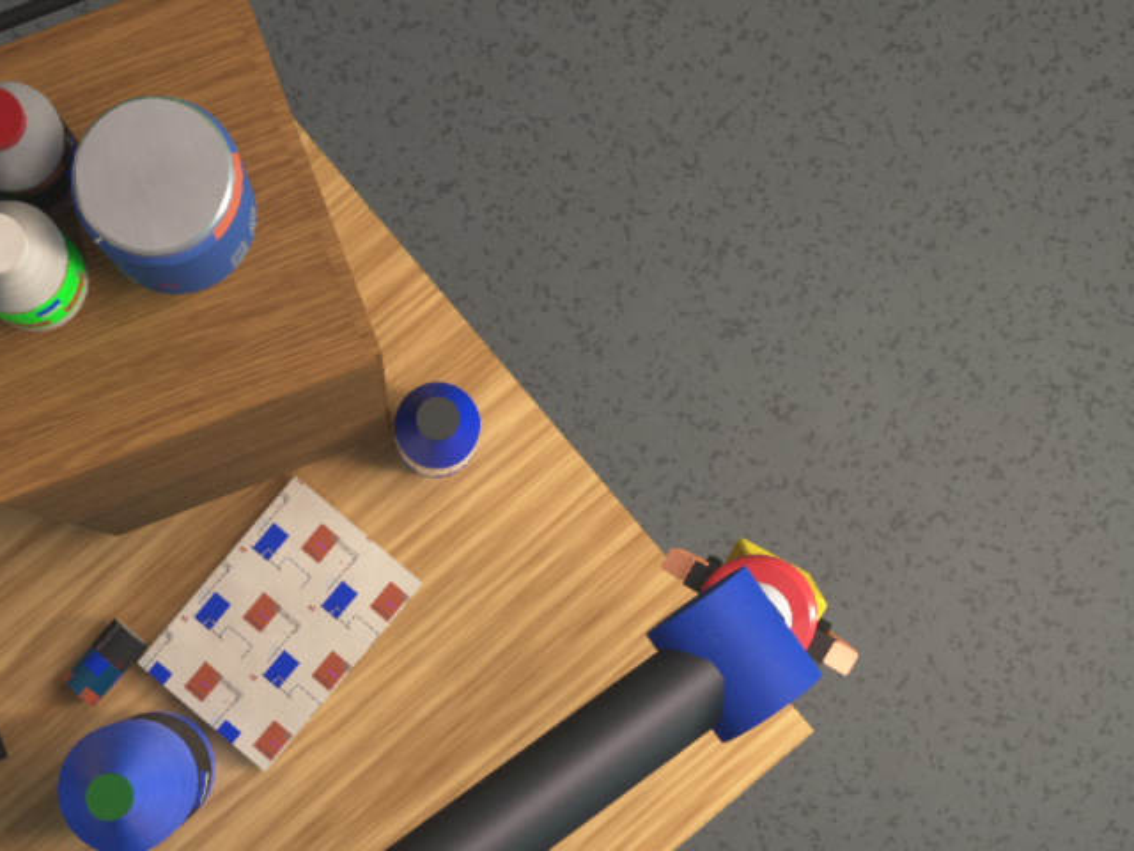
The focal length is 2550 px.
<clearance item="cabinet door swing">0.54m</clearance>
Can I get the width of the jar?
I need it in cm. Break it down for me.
Depth: about 127.1 cm
Edges: (90, 231), (239, 157)
Size in pixels = sqrt((239 - 90)^2 + (231 - 157)^2) = 166 px
Real size = depth * size in pixels / focal length = 127.1 * 166 / 2550 = 8.3 cm
